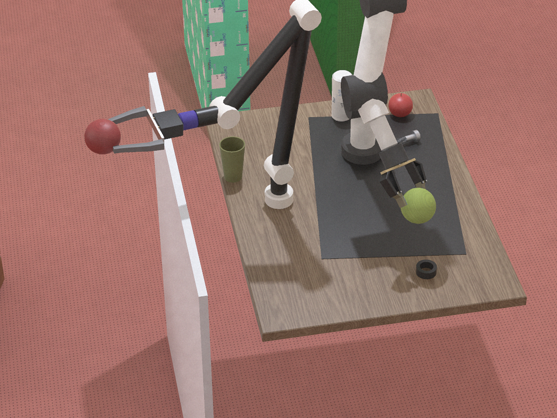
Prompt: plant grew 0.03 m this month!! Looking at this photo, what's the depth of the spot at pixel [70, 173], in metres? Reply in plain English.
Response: The depth of the spot at pixel [70, 173] is 5.3 m.

